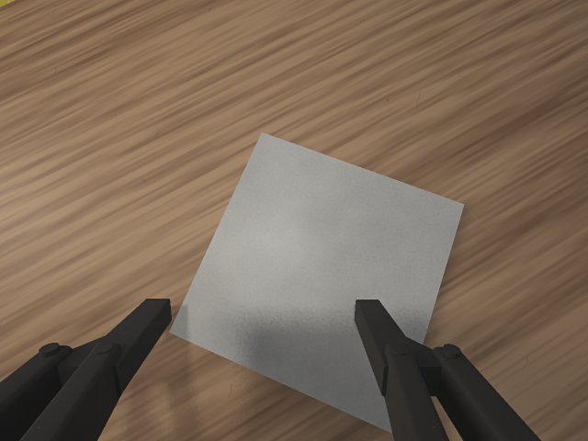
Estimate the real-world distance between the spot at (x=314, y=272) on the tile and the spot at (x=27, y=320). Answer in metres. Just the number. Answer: 0.134
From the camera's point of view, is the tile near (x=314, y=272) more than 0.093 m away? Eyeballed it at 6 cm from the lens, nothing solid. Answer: yes
